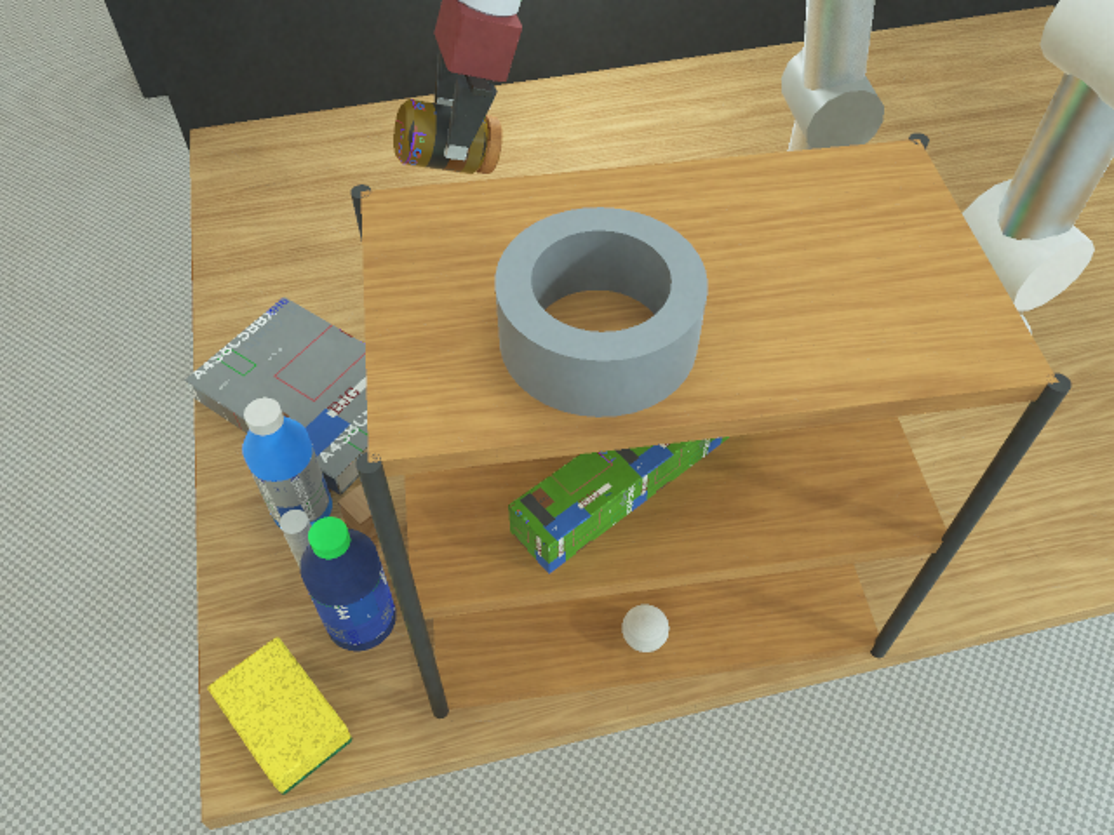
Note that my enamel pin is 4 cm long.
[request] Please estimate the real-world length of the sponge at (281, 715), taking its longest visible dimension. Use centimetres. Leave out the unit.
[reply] 11
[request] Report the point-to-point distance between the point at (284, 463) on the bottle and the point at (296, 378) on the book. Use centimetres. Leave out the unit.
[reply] 18
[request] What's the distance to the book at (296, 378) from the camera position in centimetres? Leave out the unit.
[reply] 99
